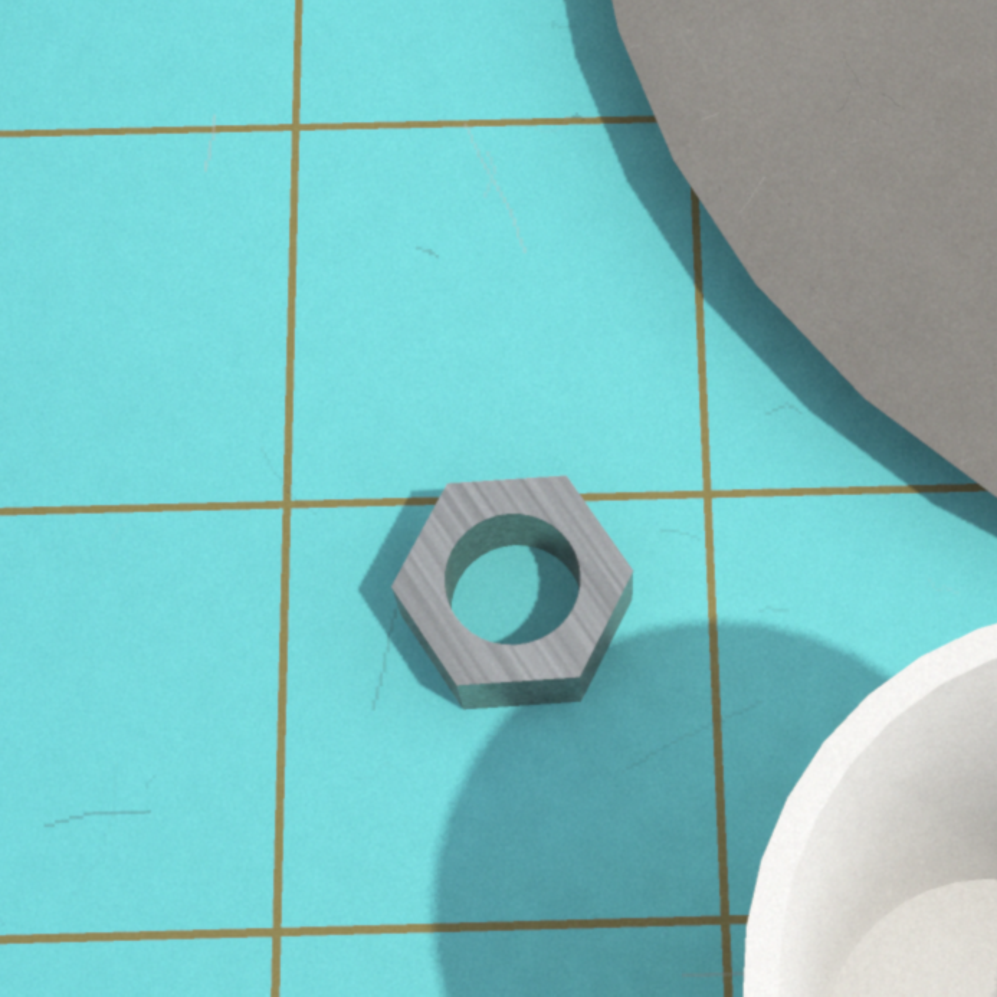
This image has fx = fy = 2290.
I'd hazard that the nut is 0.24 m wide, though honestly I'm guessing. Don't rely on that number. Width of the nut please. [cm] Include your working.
Depth: about 27.9 cm
Edge pixels: (395, 600), (632, 584)
Size in pixels = sqrt((632 - 395)^2 + (600 - 584)^2) = 238 px
True size = depth * size in pixels / focal length = 27.9 * 238 / 2290 = 2.9 cm
